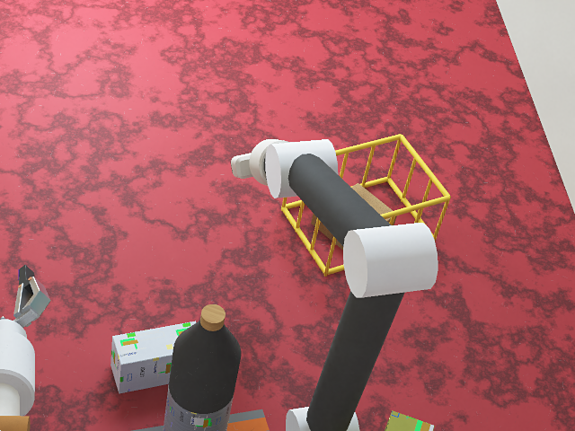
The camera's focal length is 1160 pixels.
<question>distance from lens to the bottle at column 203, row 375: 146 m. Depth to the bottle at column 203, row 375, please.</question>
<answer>I think there's been a mix-up: it looks like 146 cm, not 146 m.</answer>
